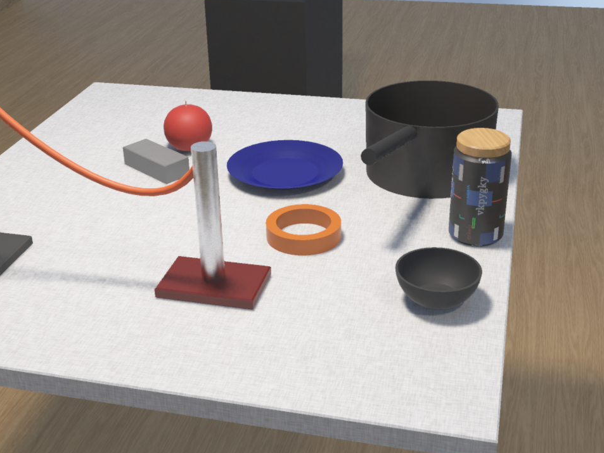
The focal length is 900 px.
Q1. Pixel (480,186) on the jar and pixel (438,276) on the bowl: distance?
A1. about 5.3 inches

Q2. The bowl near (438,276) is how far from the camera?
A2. about 44.4 inches

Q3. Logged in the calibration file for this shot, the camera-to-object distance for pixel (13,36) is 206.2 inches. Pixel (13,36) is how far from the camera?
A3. 206.2 inches

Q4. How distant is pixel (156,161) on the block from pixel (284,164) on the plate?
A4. about 8.1 inches

